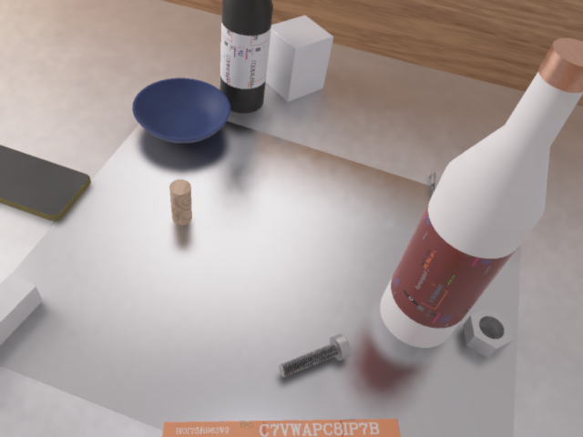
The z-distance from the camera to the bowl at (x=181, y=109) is 67.6cm.
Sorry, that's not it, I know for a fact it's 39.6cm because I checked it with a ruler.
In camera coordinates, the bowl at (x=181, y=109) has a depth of 39.6cm.
